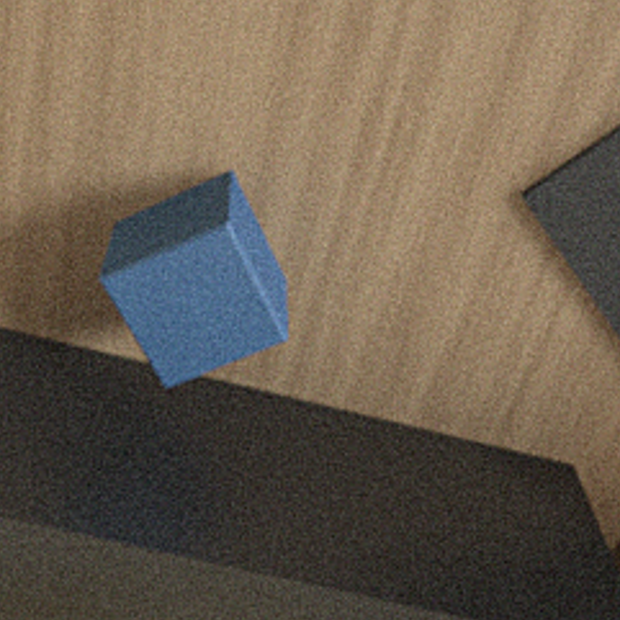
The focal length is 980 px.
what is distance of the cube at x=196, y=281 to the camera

0.185m

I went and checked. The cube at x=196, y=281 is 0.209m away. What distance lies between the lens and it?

0.209m

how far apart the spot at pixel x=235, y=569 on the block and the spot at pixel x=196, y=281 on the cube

0.061m

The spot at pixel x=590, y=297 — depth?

0.25m

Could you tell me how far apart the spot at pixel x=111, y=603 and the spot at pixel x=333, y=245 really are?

0.099m

